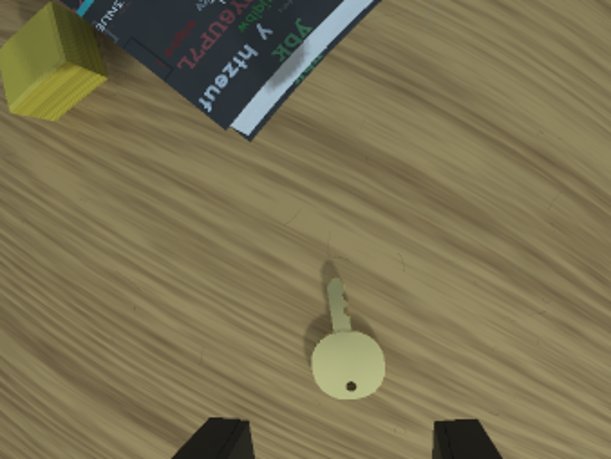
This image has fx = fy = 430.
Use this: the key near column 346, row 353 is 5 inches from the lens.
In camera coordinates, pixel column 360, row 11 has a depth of 5 inches.
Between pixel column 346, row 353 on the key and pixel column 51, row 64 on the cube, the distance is 5 inches.
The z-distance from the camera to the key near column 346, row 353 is 5 inches.
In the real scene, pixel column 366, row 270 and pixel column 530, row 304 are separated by 2 inches, point to point.
